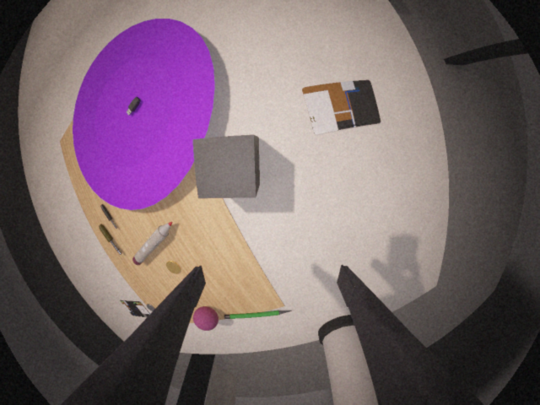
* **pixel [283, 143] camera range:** 0.189 meters
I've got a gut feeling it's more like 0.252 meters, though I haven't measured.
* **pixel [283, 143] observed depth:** 0.189 meters
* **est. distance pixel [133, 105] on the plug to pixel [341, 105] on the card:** 0.243 meters
